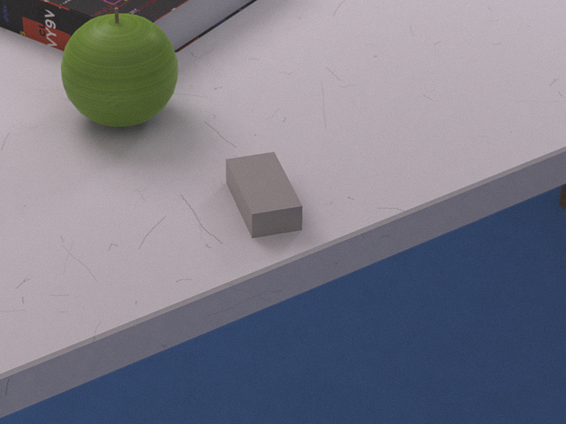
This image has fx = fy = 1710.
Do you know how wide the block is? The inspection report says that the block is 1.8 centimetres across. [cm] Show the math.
True size = 1.8 cm (given)
So the width is 1.8 cm.
